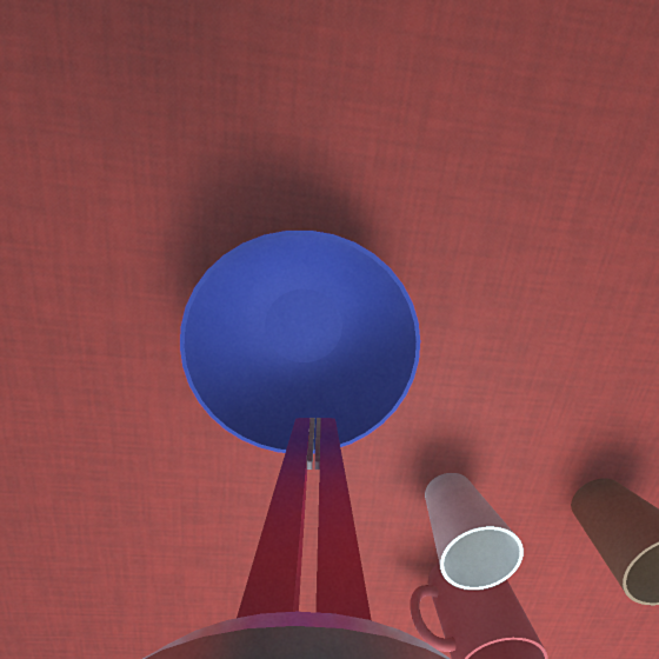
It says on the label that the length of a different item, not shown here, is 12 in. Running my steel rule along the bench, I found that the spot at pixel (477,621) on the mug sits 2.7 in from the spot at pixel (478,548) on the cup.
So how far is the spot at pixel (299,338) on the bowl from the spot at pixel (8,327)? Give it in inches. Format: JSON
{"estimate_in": 9.5}
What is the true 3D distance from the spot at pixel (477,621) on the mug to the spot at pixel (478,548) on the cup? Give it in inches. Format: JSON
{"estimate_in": 2.7}
